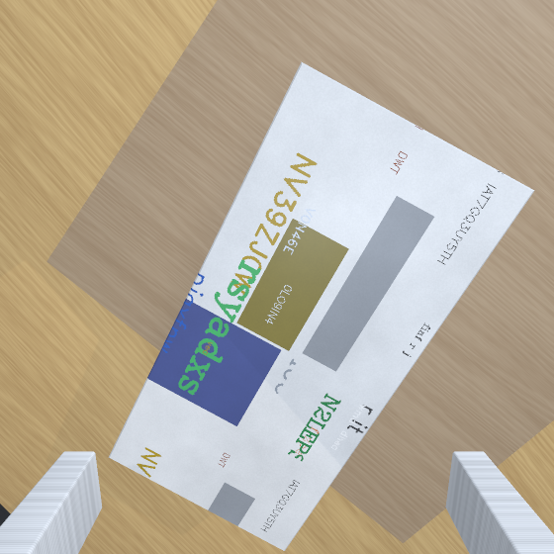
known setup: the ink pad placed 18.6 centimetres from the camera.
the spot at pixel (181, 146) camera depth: 28 centimetres
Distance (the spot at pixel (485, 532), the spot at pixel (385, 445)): 25.3 centimetres
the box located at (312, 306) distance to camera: 20.6 centimetres
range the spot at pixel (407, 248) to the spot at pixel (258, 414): 11.8 centimetres
